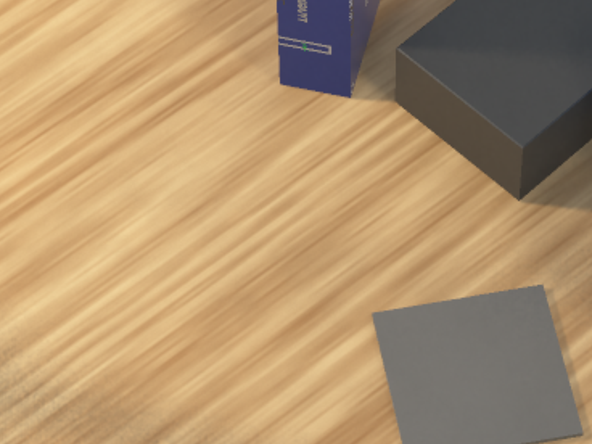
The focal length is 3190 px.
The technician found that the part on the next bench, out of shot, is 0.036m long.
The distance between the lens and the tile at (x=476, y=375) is 1.62m.
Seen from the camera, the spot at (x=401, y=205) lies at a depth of 1.68m.
